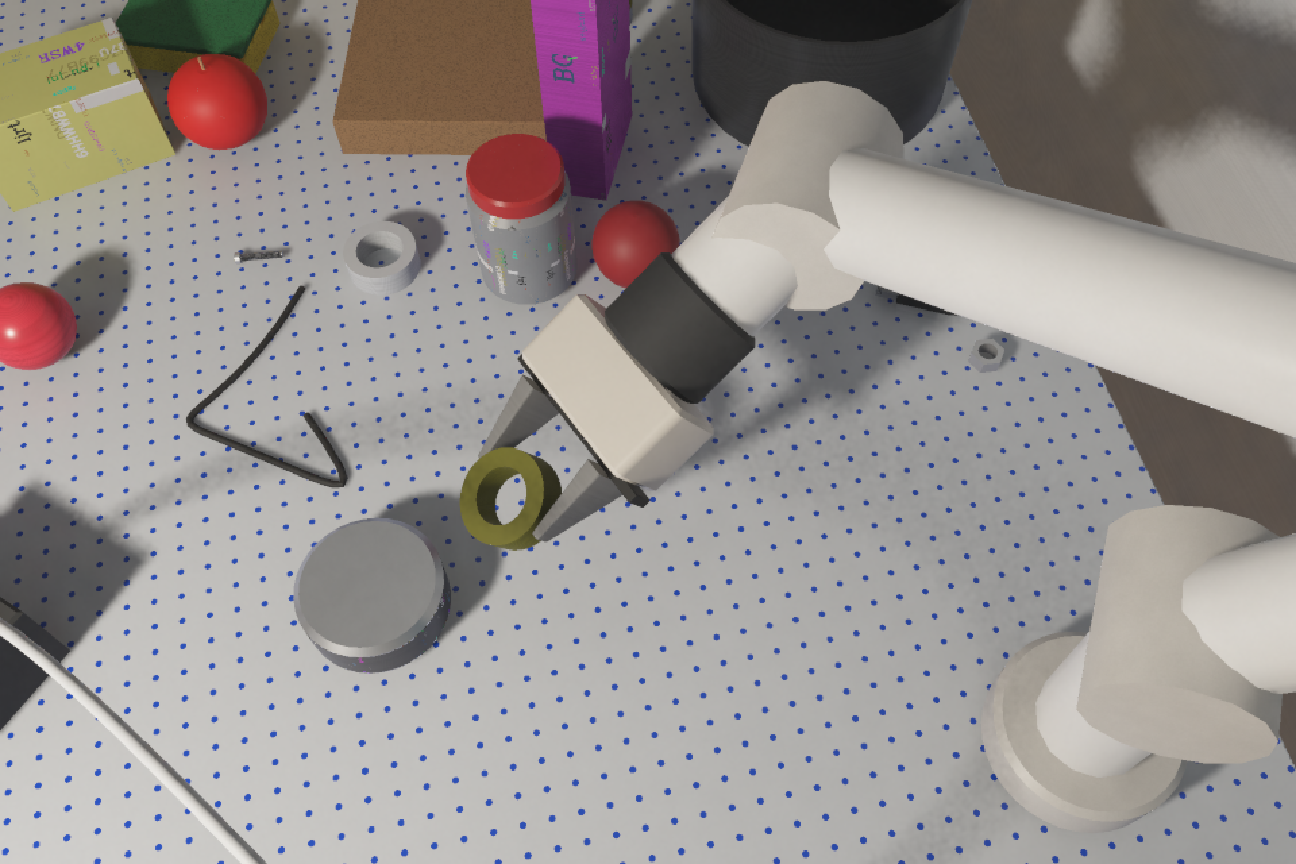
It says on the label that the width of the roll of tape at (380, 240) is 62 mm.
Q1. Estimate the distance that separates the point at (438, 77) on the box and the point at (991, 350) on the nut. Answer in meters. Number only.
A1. 0.56

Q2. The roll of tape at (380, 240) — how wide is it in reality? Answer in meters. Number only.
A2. 0.062

